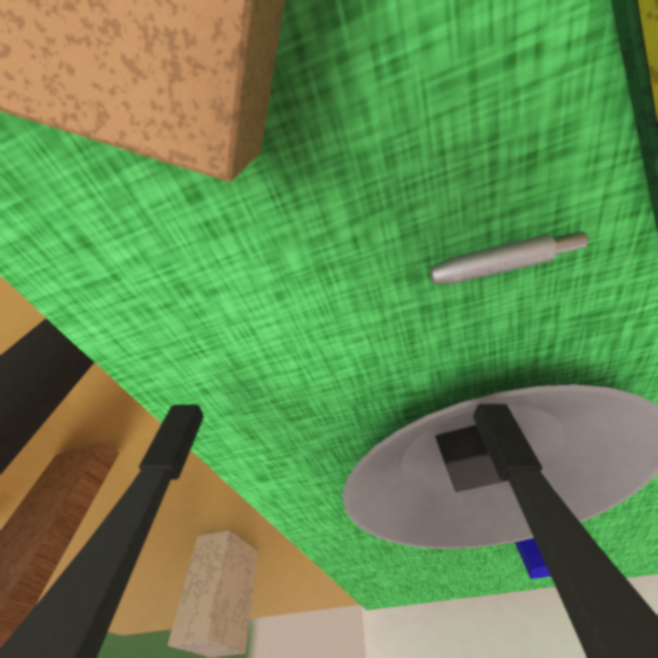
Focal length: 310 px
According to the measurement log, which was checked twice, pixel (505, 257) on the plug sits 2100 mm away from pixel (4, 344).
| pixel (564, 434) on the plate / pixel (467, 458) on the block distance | 76 mm |
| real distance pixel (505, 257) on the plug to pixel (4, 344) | 2100 mm |
